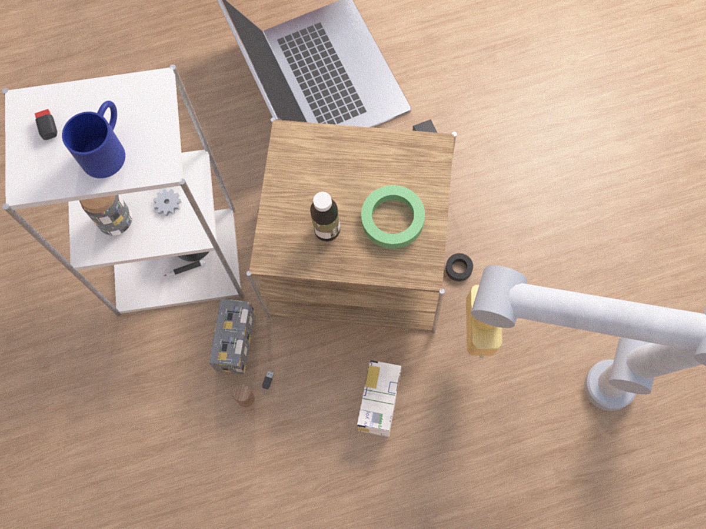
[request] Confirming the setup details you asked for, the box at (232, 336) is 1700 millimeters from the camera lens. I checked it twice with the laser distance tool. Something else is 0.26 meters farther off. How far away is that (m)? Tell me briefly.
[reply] Going by the figure you gave, it's 1.96 meters.
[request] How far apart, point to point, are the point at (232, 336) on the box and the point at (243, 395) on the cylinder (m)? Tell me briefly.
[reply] 0.12 meters
